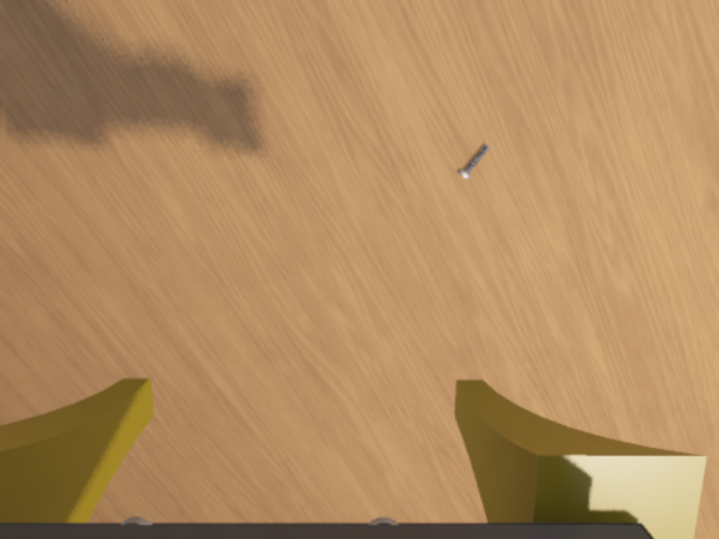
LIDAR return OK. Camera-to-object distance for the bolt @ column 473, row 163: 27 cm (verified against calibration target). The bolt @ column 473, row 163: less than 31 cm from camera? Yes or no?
Yes
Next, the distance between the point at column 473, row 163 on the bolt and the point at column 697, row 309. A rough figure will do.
It comes to 16 cm.
